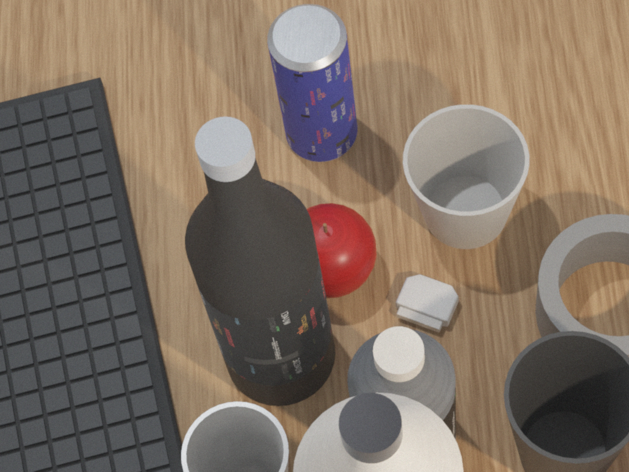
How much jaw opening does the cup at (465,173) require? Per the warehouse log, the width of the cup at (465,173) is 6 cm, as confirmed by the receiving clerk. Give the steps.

Actual size = 6.0 cm, as given
There's nothing to calculate: the width is 6.0 cm.
